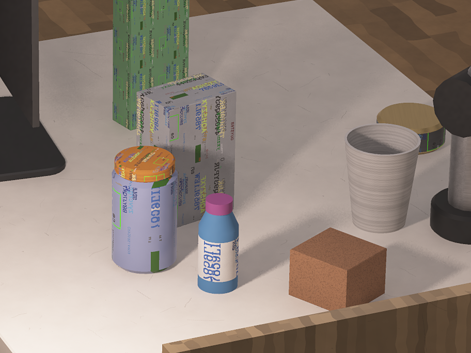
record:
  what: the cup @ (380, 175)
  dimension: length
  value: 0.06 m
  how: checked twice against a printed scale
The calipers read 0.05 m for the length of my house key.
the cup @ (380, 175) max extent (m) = 0.06
